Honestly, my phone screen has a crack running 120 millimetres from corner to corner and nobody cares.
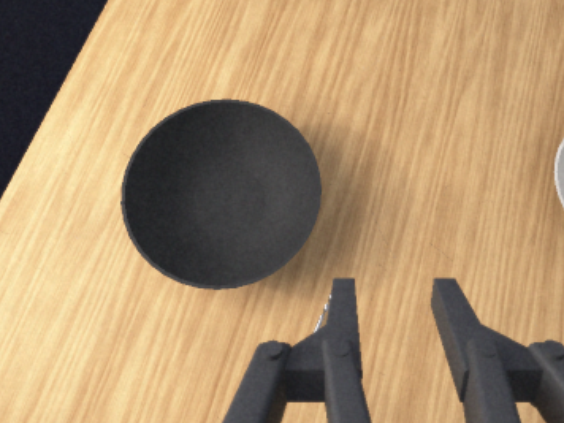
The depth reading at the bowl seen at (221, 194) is 413 millimetres.
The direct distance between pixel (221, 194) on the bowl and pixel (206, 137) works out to 53 millimetres.
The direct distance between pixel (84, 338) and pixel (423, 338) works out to 282 millimetres.
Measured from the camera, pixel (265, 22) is 459 millimetres away.
